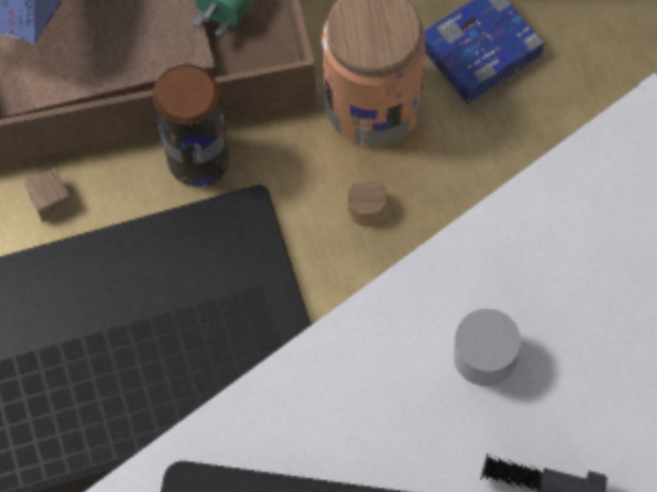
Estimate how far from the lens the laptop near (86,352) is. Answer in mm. 1678 millimetres
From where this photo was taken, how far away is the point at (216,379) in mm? 1667 millimetres
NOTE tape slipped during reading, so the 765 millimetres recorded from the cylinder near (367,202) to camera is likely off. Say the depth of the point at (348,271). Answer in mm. 1712 millimetres
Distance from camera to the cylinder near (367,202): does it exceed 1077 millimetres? Yes
